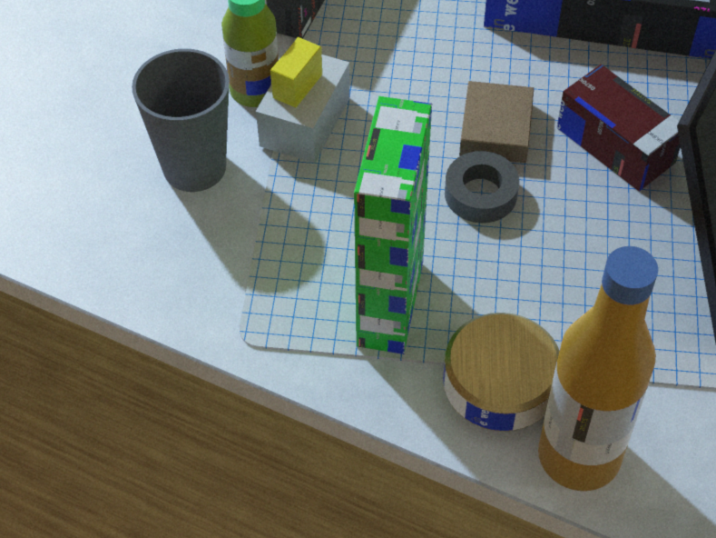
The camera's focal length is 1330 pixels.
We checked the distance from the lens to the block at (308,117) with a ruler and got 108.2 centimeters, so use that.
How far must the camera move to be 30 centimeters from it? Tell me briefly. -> That would be 78.2 centimeters.
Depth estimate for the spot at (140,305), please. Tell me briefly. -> That's 103.3 centimeters.
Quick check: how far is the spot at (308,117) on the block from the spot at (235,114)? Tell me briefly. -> It comes to 9.3 centimeters.
